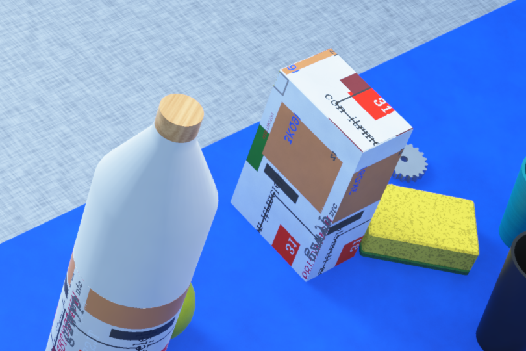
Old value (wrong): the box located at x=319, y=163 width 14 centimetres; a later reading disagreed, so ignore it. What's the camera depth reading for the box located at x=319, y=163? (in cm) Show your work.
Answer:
True span ≈ 12.0 cm
Opposite edges: (255, 135), (382, 194)
Span in the image = √((382 − 255)² + (194 − 135)²) = 140 px
Focal length ≈ 1670 px
Distance from the camera = focal length × true span / span in the image = 1670 × 12.0 / 140 = 143.1 cm
